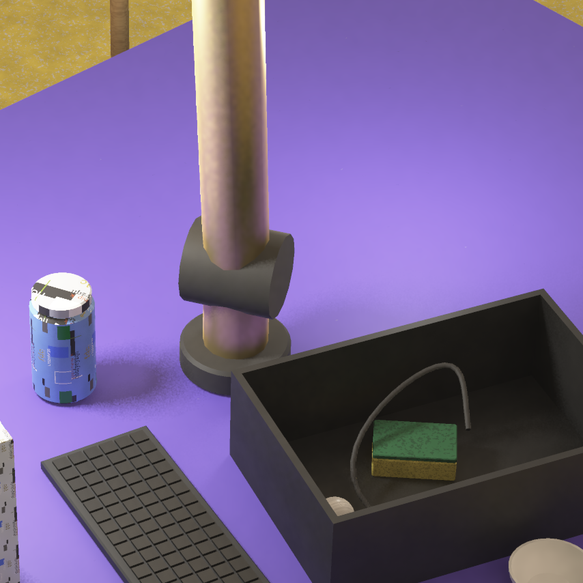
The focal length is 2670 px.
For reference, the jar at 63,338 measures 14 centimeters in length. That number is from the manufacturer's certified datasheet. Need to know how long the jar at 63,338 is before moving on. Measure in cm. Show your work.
True span = 14.0 cm (from the question)
So the length is 14.0 cm.
